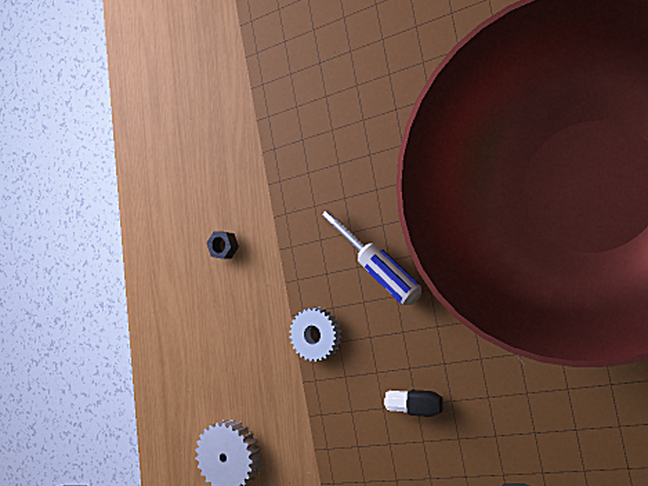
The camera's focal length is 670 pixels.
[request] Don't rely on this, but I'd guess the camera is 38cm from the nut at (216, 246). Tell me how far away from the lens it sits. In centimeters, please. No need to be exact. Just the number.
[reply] 50
